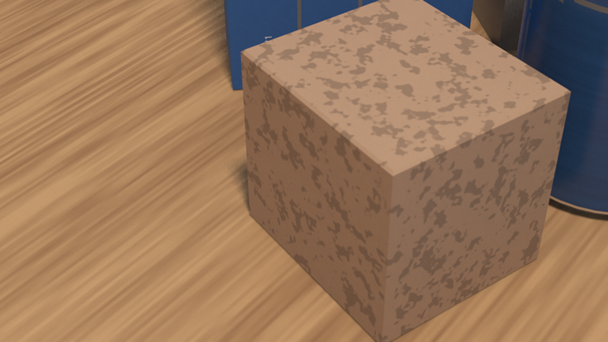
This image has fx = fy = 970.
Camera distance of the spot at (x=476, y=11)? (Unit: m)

The camera is 0.408 m from the spot at (x=476, y=11).

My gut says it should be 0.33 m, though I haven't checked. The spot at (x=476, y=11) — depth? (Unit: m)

Around 0.408 m.

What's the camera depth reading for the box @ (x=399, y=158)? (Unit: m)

Its depth is about 0.234 m.

